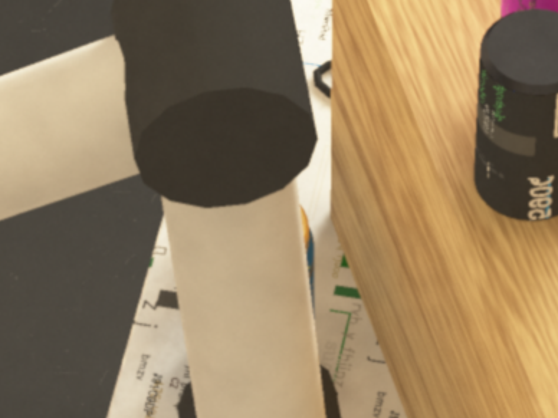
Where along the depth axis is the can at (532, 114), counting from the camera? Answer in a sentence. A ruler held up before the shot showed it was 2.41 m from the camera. No need to estimate: it's 2.41 m.
